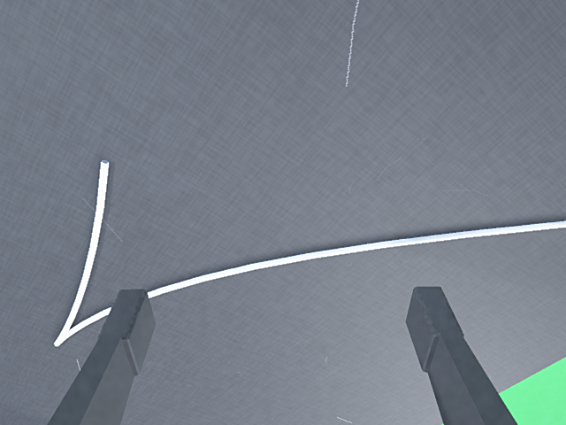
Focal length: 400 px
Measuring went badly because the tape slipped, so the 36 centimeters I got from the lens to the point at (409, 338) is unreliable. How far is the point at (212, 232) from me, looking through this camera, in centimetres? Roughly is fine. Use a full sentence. The camera sees the point at (212, 232) at a depth of 22 centimeters.
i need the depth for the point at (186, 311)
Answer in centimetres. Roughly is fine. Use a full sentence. The point at (186, 311) is at a depth of 25 centimeters.
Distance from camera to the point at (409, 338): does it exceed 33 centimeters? nope
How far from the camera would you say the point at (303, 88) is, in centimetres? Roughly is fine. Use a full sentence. Relative to the camera, the point at (303, 88) sits at a depth of 17 centimeters.
